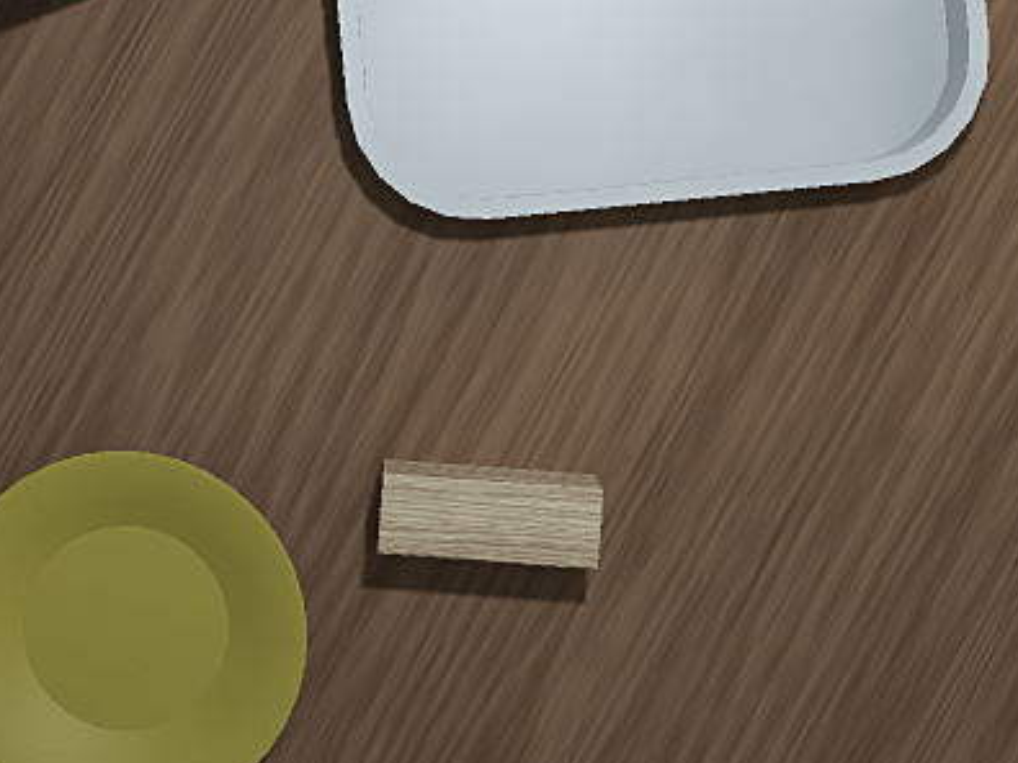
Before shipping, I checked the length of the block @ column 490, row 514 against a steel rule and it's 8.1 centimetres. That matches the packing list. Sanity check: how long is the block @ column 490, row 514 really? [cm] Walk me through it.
True span ≈ 8.1 cm, as given
There's nothing to calculate: the length is 8.1 cm.
